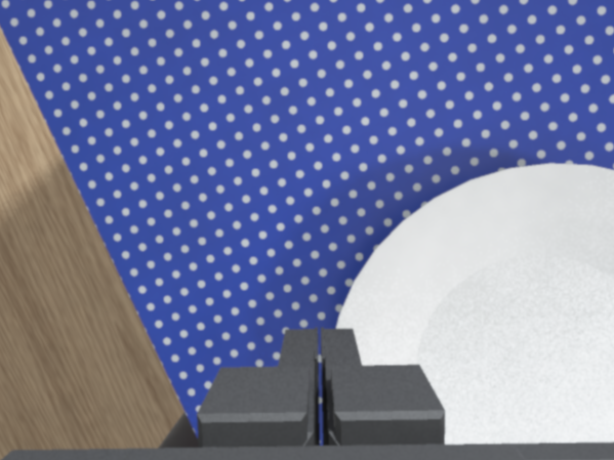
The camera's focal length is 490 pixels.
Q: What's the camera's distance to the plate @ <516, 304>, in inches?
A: 11.2 inches
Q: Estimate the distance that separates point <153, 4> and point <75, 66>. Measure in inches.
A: 2.4 inches
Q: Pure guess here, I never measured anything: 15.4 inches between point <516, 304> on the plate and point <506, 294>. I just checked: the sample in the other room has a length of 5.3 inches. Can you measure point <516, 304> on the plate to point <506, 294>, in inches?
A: 0.3 inches
